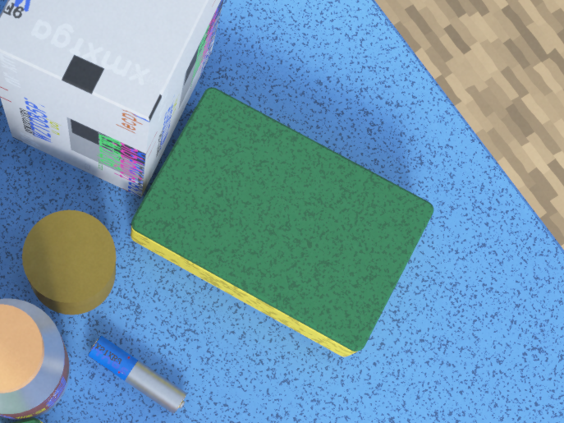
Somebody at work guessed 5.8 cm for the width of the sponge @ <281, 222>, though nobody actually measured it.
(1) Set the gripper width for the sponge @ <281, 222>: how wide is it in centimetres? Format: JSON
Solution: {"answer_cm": 7.4}
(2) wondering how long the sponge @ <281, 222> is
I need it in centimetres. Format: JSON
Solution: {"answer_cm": 10.8}
